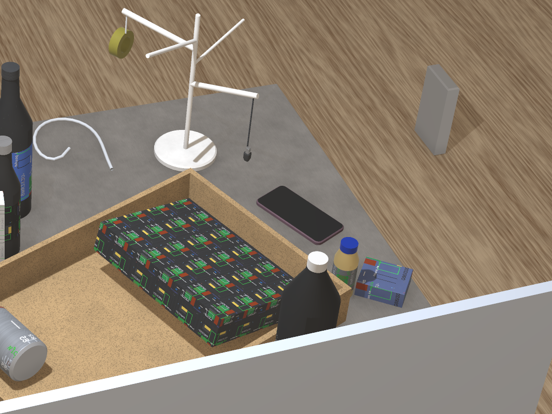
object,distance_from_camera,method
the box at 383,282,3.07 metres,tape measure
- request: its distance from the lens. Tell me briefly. 3.07 metres.
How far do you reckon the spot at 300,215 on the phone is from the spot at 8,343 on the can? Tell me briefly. Straight line: 0.73 metres.
